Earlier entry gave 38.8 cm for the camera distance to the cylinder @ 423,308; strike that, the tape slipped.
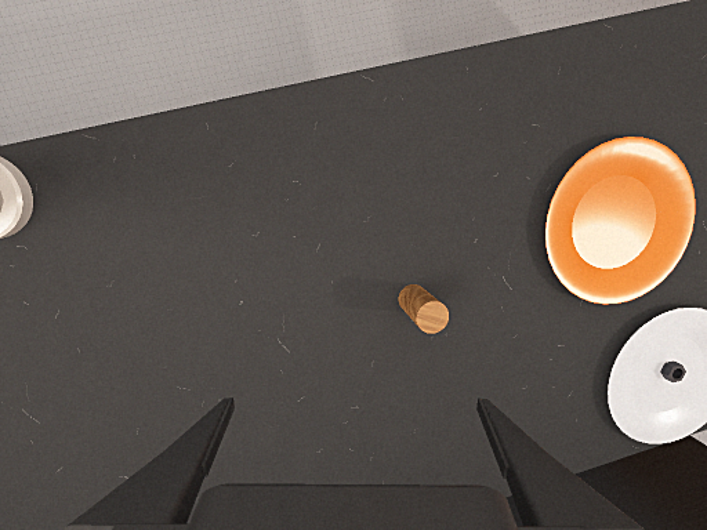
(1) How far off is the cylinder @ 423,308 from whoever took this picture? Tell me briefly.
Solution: Around 42.6 cm.
